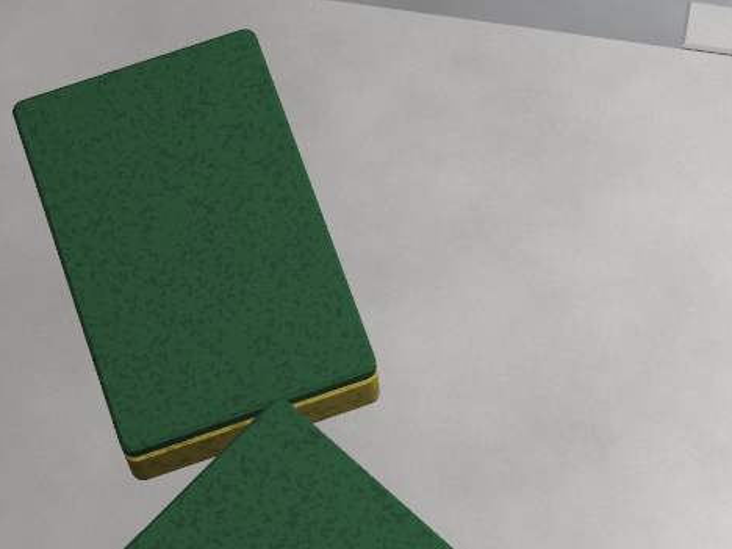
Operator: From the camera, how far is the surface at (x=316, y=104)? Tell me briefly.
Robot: Its depth is about 67.3 cm.
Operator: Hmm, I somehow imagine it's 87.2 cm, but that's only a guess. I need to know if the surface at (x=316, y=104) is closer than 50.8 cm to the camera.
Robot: No.
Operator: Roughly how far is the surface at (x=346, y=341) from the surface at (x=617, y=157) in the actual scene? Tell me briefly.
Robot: They're about 9.3 cm apart.
